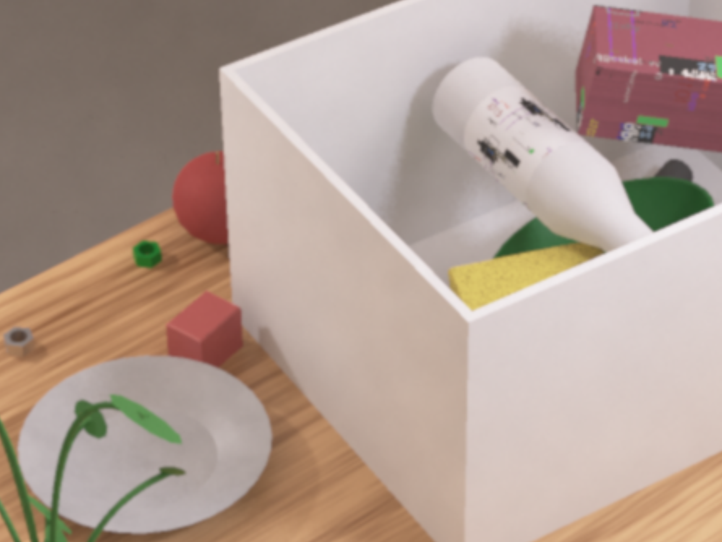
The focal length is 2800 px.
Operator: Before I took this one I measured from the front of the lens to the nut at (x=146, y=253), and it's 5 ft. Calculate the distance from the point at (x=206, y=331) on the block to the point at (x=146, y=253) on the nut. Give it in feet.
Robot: 0.3
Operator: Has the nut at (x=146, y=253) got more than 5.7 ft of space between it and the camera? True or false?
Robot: false
